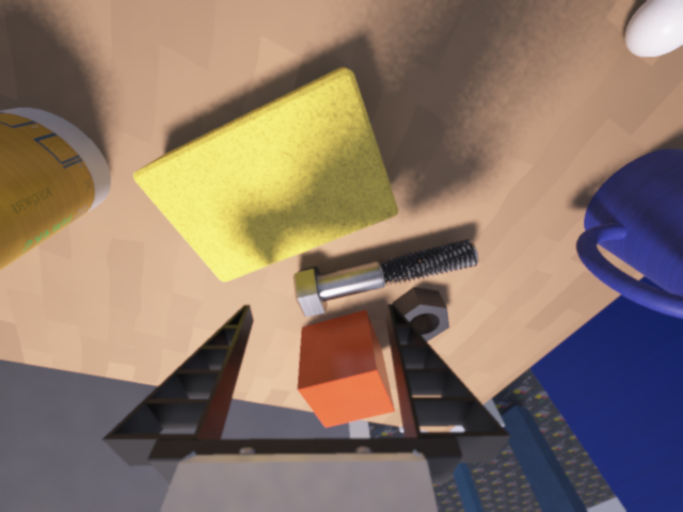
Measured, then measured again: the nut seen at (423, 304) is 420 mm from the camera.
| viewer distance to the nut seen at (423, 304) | 420 mm. |
